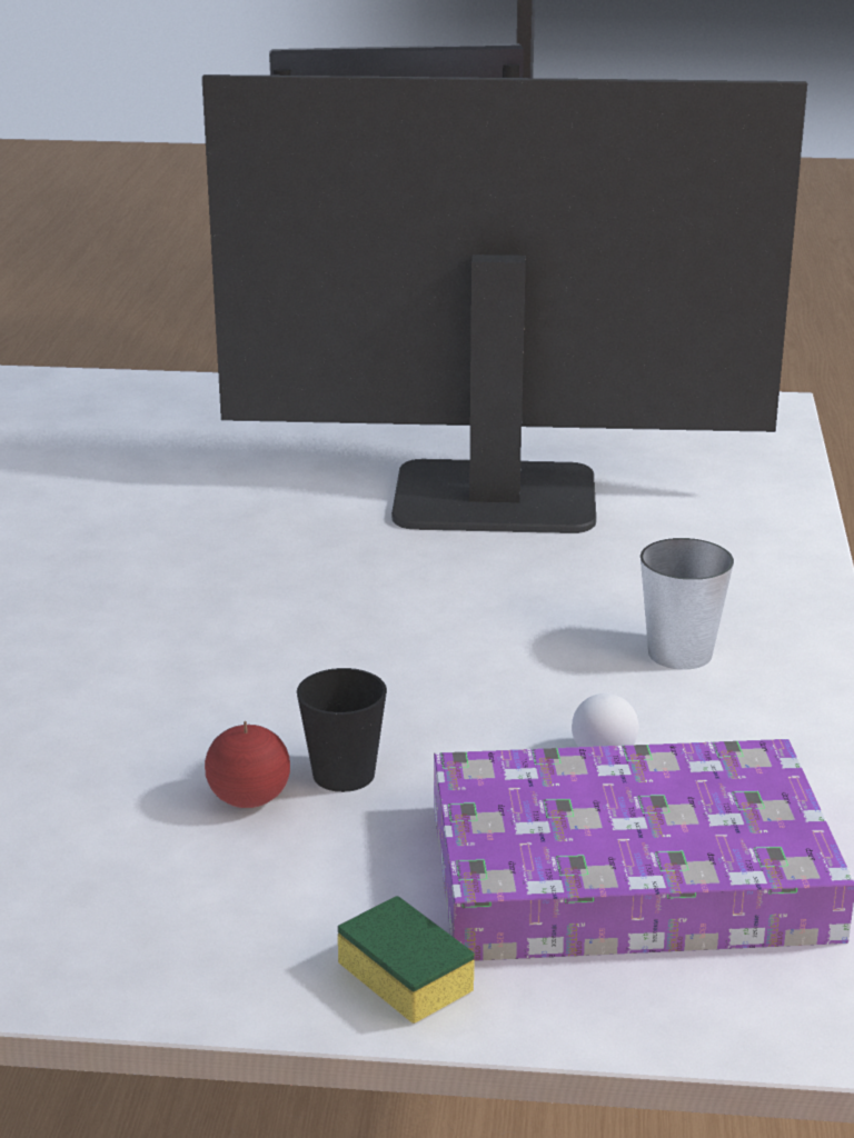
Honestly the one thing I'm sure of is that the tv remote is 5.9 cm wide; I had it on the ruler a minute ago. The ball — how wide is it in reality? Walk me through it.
Distance ≈ 155.4 cm
Edge pixels: (572, 720), (637, 720)
Apparent size = 637 - 572 = 65 px
Focal length ≈ 1850 px
Physical size = distance × apparent size / focal length = 155.4 × 65 / 1850 = 5.5 cm
